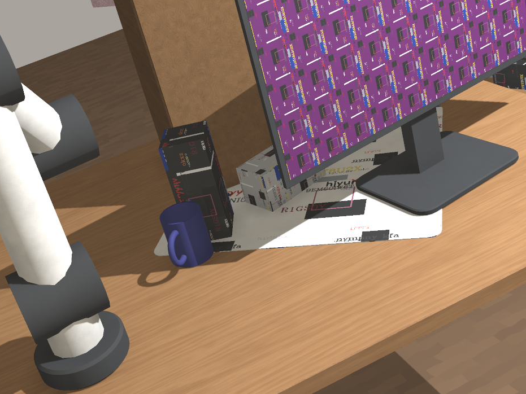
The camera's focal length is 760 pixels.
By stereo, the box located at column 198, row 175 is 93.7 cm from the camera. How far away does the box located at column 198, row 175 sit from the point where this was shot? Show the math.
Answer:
Depth ≈ 93.7 cm (given)
There's nothing to calculate: the depth is 93.7 cm.
